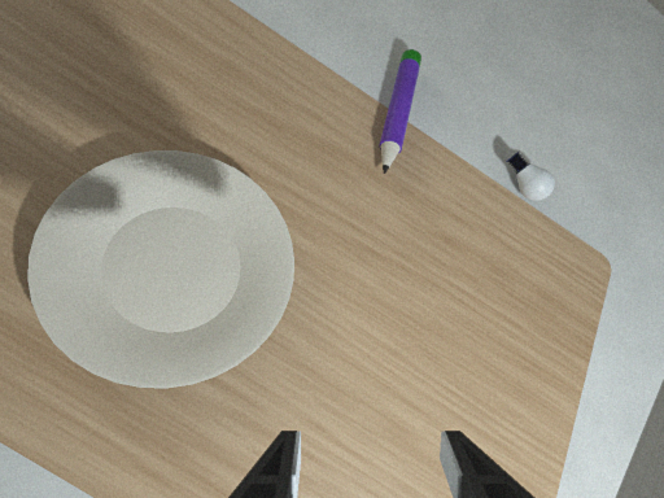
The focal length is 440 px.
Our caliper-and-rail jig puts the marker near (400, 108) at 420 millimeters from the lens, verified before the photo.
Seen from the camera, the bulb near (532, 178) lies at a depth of 431 millimeters.
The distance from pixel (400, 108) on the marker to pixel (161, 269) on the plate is 262 millimeters.
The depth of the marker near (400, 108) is 420 millimeters.
